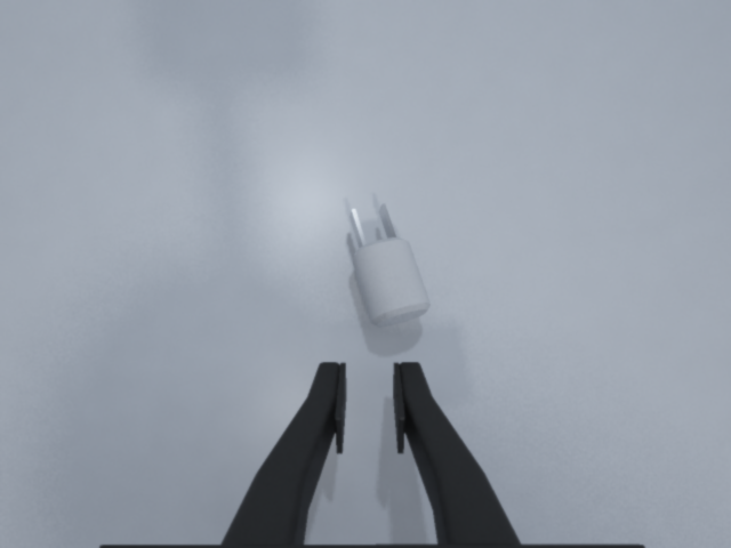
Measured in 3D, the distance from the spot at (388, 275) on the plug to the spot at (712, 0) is 13 in.
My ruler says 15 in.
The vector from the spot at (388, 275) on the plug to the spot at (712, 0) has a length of 15 in.
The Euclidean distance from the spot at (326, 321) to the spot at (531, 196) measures 5 in.
